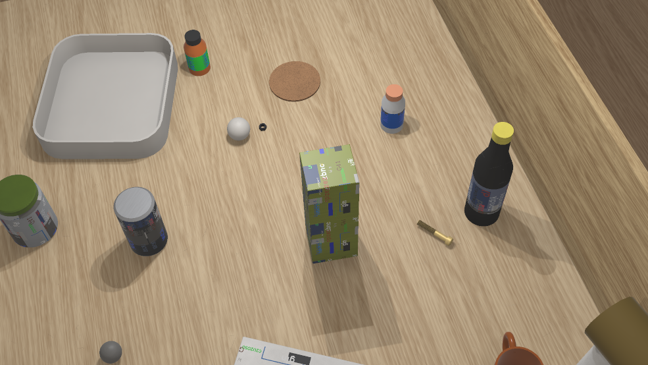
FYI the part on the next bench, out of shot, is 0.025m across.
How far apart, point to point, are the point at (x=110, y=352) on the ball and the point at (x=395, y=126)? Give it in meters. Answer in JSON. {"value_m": 0.634}
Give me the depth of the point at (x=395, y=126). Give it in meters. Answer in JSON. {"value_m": 1.472}
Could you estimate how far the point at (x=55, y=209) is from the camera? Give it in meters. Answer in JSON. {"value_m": 1.414}
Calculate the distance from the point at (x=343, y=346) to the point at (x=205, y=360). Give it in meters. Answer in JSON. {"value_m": 0.216}
